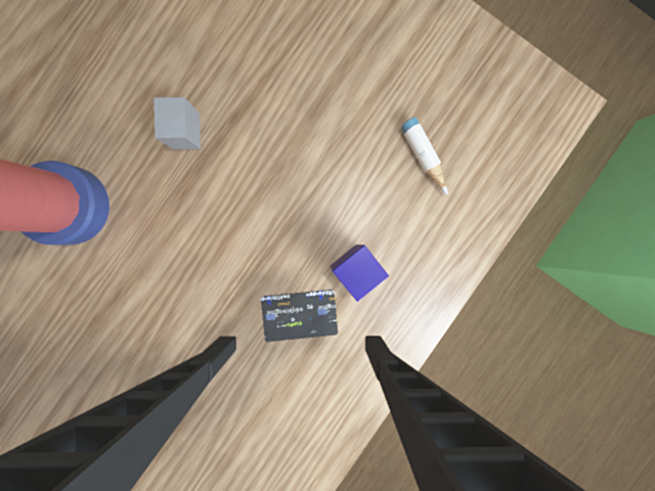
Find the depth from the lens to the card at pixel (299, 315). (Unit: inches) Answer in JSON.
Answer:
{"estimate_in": 10.6}
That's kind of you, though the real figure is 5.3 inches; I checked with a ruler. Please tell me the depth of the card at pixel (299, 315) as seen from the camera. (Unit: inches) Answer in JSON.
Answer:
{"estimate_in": 5.3}
